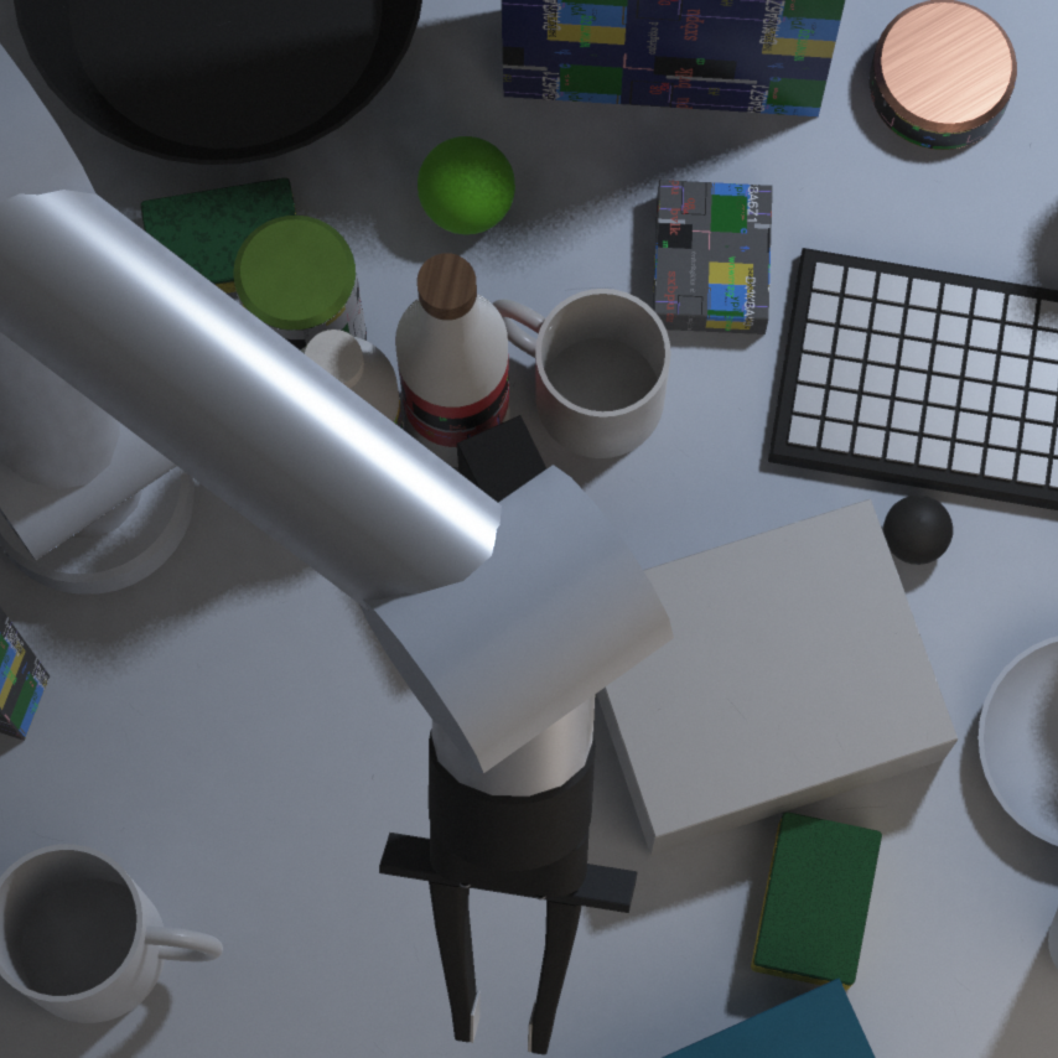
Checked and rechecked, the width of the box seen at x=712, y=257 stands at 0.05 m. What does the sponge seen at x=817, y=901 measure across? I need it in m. 0.04 m.
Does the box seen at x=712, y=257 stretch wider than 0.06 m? No.
